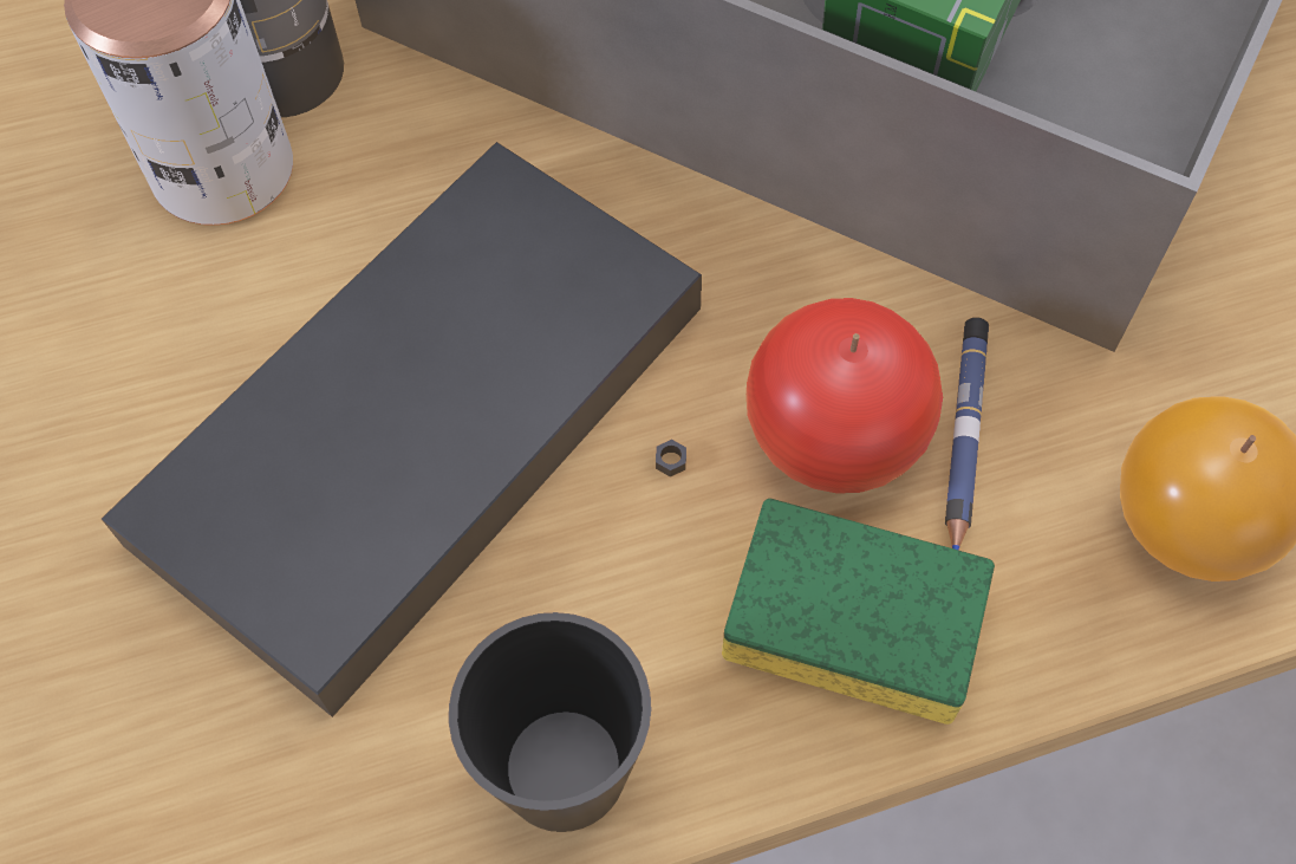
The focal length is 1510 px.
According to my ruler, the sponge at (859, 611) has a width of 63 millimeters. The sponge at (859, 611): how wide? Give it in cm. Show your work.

True span = 6.3 cm (your figure)
There's nothing to calculate: the width is 6.3 cm.
